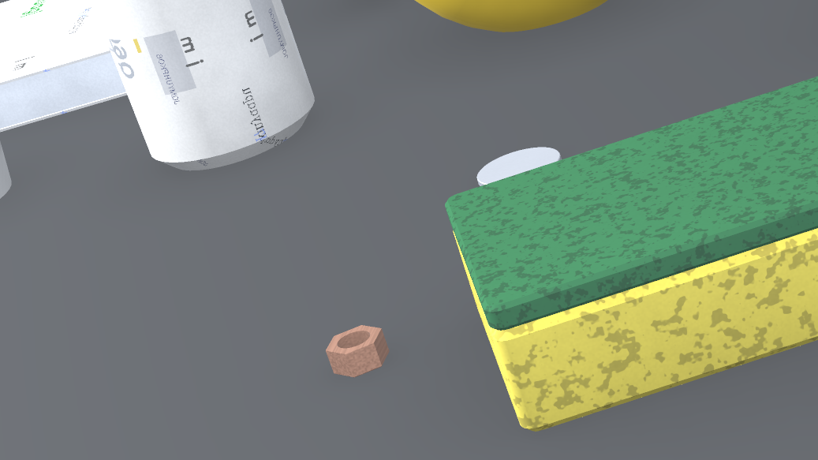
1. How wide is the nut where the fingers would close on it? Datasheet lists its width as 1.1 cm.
1.1 cm
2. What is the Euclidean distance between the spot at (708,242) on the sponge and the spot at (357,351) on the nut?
About 7.6 cm
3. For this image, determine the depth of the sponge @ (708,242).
About 27.6 cm
